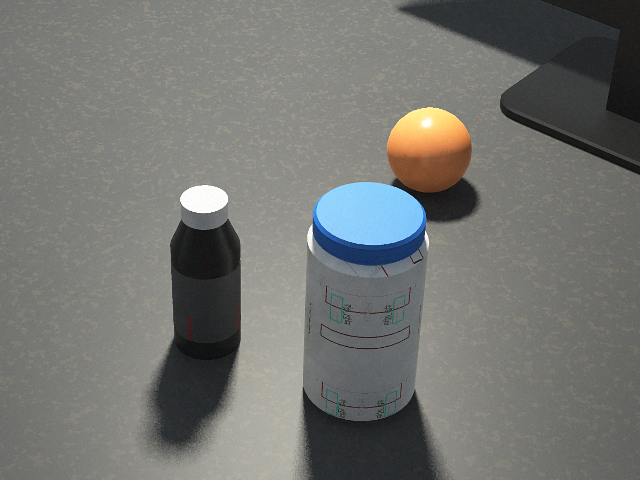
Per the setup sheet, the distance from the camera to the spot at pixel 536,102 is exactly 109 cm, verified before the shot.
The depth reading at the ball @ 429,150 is 96 cm.
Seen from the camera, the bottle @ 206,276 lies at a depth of 81 cm.
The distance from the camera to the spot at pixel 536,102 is 109 cm.
